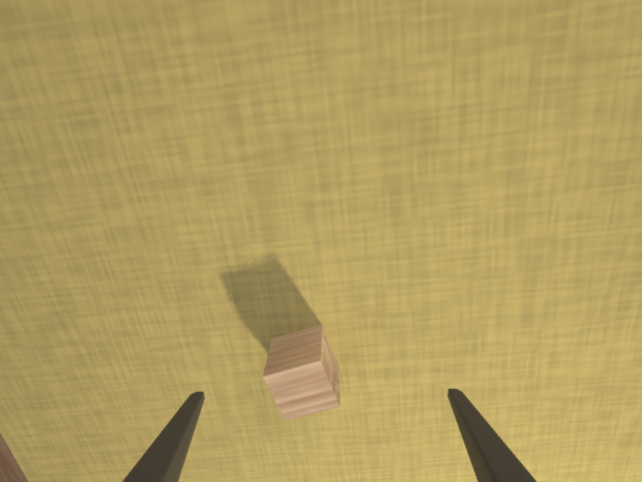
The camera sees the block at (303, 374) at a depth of 21.9 cm.
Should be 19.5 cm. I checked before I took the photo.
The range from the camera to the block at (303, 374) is 19.5 cm.
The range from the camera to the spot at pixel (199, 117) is 18 cm.
